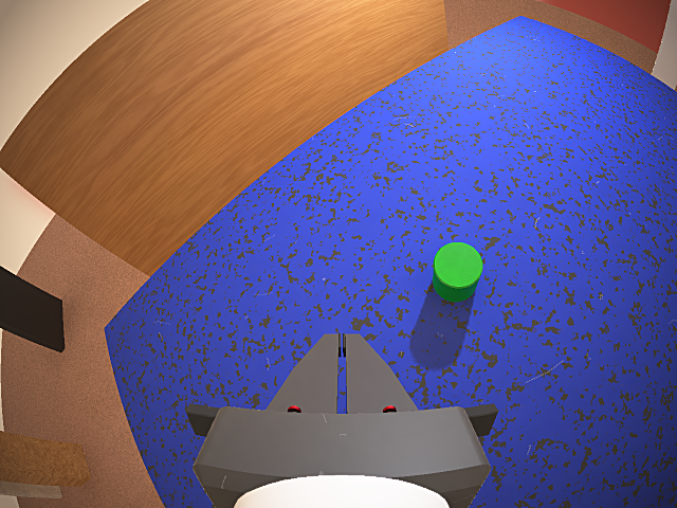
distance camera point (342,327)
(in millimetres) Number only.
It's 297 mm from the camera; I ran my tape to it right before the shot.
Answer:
297
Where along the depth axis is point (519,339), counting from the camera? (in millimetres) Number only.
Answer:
240
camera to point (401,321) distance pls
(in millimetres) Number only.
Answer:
283
